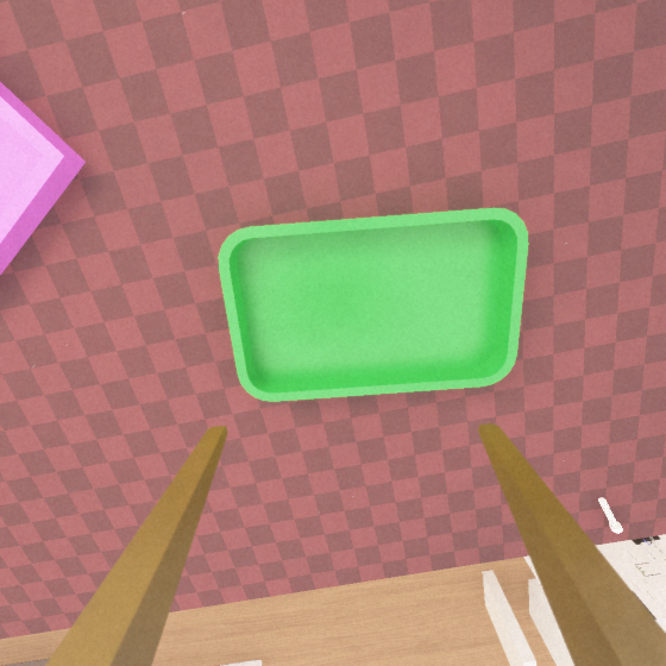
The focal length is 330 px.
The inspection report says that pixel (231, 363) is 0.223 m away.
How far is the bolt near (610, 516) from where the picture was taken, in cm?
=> 26 cm.
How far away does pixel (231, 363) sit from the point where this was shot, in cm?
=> 22.3 cm.
